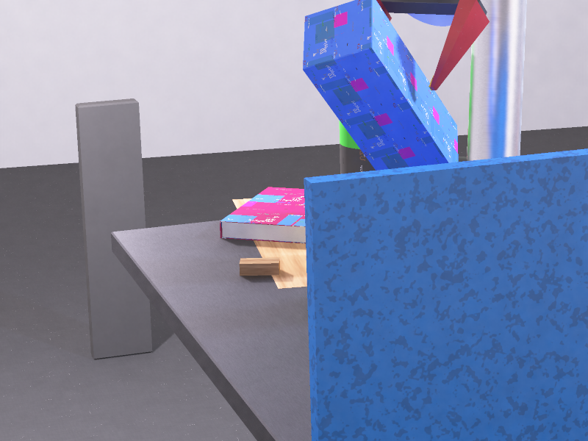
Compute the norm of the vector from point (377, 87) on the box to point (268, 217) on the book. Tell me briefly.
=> Point (377, 87) on the box and point (268, 217) on the book are 0.7 meters apart.
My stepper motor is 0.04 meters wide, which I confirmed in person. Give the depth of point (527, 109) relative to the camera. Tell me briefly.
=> Point (527, 109) sits 6.02 meters from the camera.
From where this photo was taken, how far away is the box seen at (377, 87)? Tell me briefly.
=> Along the camera's viewing axis, the box seen at (377, 87) is 1.65 meters out.
